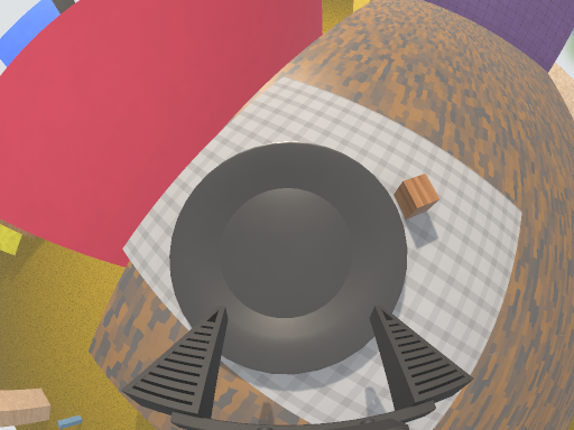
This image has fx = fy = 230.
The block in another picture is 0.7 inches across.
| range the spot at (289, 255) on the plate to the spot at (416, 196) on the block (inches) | 5.2 |
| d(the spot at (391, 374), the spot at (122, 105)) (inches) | 25.1 |
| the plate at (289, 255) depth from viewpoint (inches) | 8.1 |
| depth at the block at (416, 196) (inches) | 7.4 |
